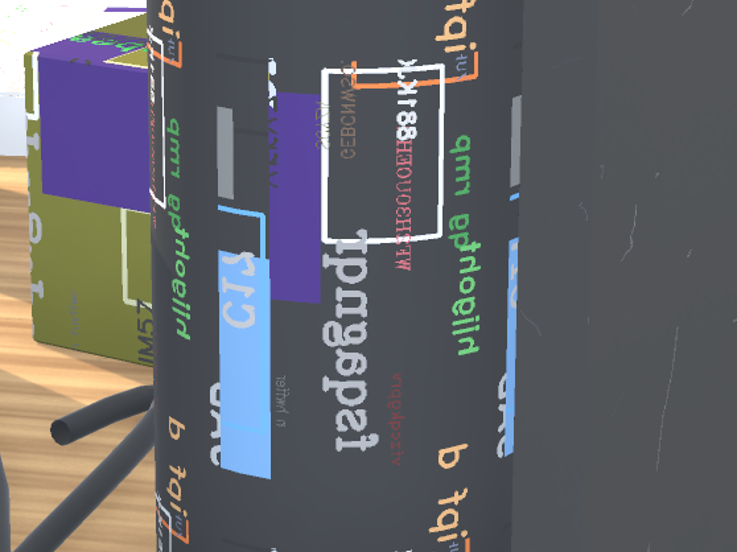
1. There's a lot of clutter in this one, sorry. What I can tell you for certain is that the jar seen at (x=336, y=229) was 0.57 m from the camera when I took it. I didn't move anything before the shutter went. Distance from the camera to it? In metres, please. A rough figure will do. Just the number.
0.57
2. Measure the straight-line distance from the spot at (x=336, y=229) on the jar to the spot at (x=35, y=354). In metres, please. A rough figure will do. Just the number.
0.25
